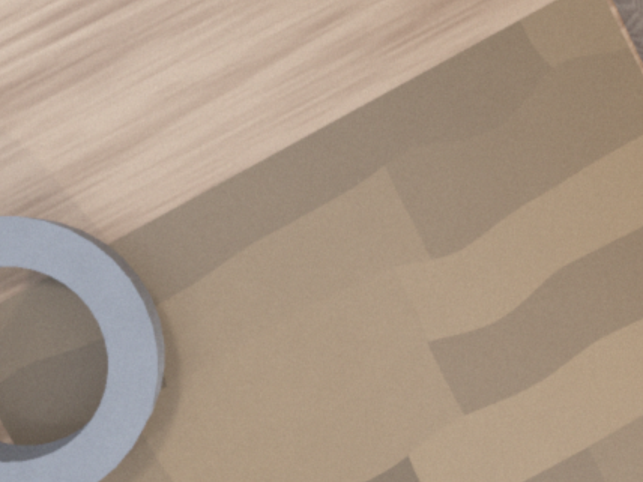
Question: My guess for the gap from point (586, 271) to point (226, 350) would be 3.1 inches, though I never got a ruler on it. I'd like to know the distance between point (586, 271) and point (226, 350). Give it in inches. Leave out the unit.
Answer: 6.2

